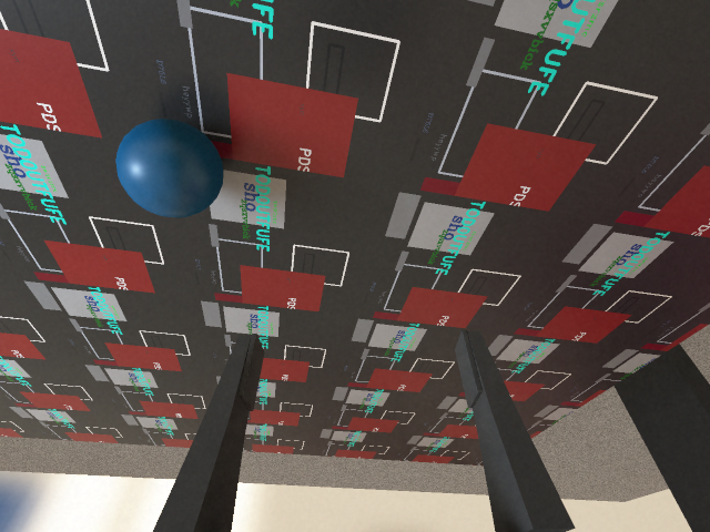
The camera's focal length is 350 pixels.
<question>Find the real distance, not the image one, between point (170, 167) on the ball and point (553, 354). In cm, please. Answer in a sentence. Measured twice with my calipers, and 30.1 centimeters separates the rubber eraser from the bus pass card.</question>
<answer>Taking depth into account, point (170, 167) on the ball and point (553, 354) are 50.7 centimeters apart.</answer>
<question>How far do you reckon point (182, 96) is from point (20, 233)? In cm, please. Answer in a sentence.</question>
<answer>The straight-line distance between point (182, 96) and point (20, 233) is 23.3 centimeters.</answer>
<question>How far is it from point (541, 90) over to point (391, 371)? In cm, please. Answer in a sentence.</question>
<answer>The direct distance between point (541, 90) and point (391, 371) works out to 40.4 centimeters.</answer>
